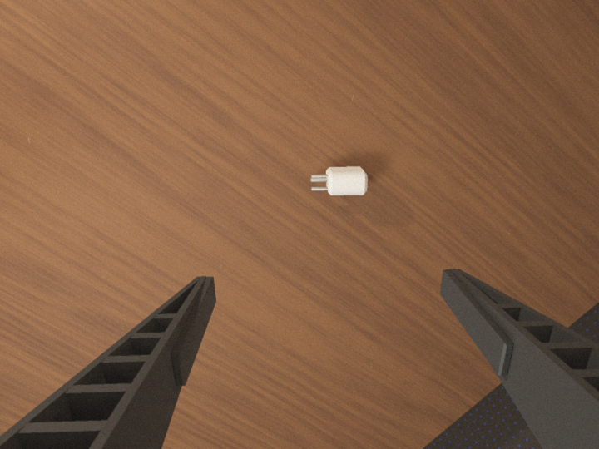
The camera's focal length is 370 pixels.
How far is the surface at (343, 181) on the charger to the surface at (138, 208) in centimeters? 21.6 cm
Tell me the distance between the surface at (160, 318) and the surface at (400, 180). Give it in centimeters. 32.2 cm
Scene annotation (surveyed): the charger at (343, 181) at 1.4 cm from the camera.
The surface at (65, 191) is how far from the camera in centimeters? 37.8 cm
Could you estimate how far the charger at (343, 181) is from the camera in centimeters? It looks closer to 34 cm, so I'd double-check that 1.4 cm.
